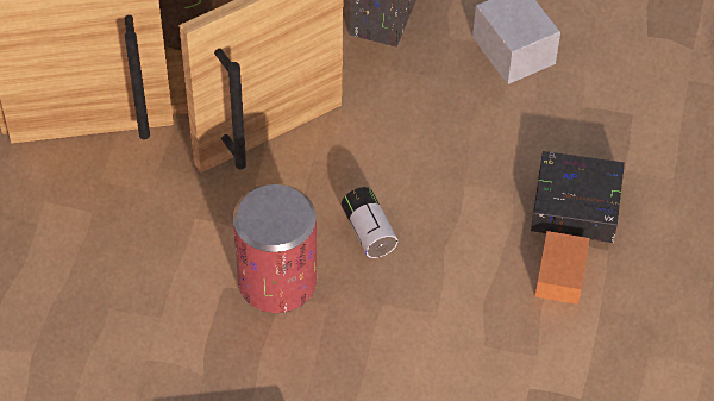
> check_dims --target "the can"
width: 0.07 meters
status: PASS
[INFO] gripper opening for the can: 0.07 meters.
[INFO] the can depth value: 1.57 meters.
